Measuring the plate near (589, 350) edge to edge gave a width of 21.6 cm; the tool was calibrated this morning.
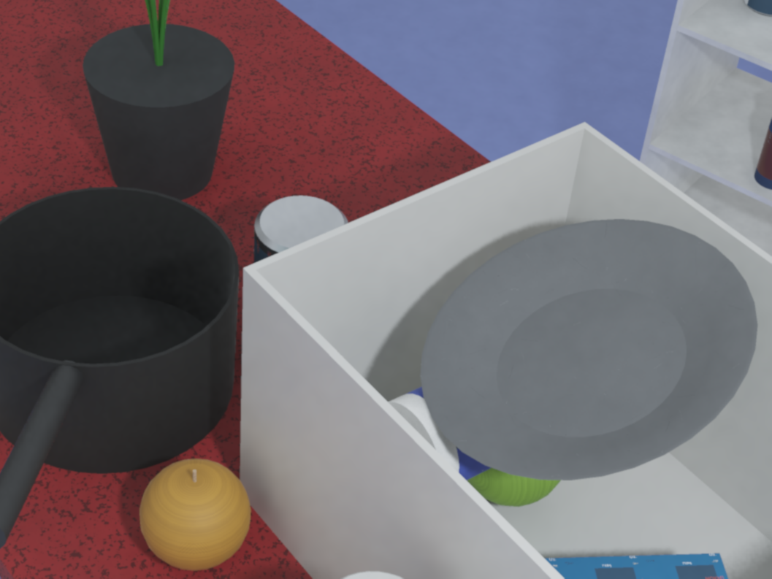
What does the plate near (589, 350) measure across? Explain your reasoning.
Actual span ≈ 21.6 cm (given)
There's nothing to calculate: the width is 21.6 cm.
